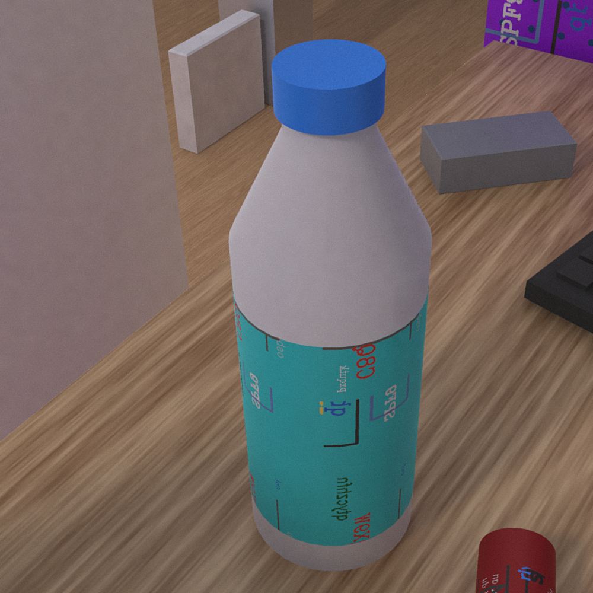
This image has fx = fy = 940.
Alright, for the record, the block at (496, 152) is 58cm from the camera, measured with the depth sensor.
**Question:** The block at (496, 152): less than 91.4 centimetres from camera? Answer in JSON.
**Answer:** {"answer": true}

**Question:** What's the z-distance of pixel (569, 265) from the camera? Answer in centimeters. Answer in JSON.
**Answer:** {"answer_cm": 50.1}

